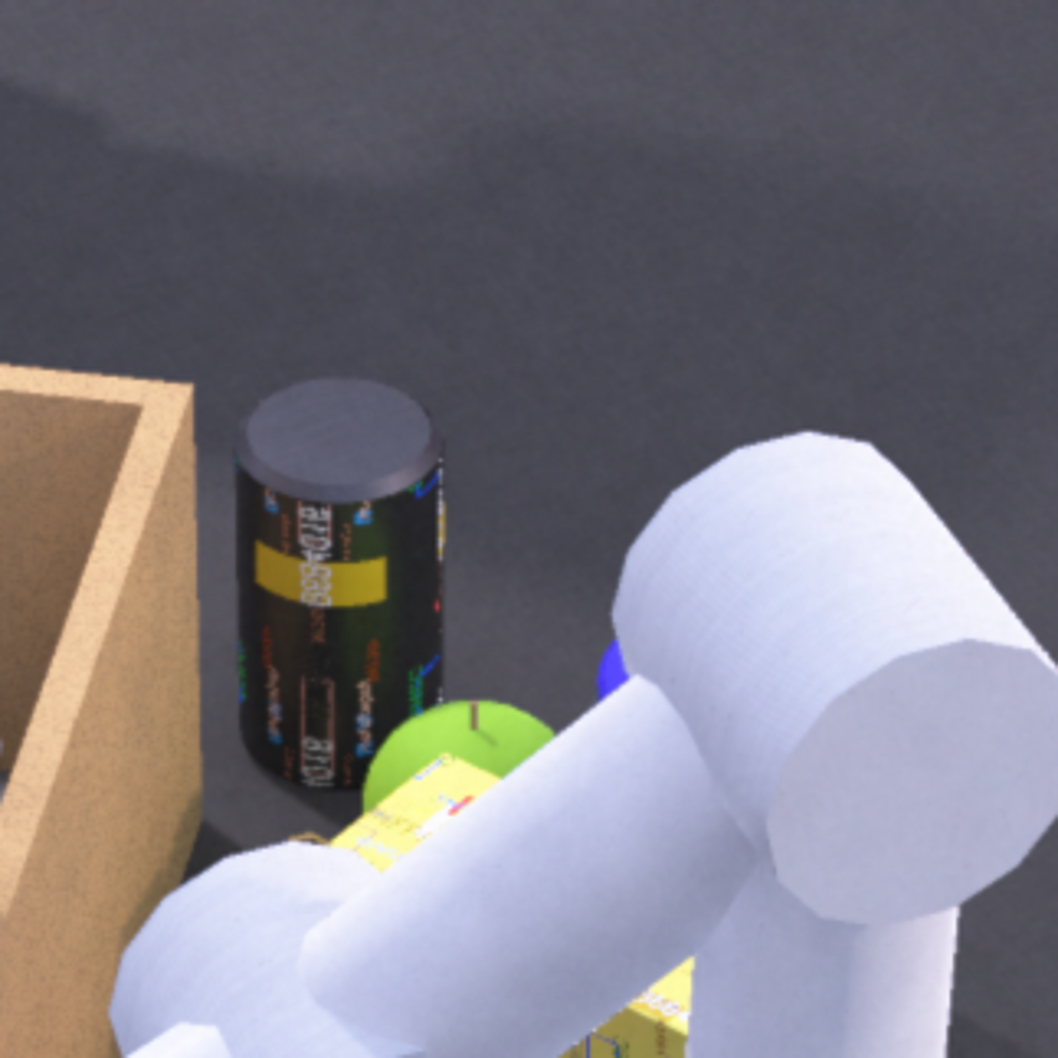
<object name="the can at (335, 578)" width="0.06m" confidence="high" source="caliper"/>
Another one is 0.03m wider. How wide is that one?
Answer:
It works out to 0.09m.
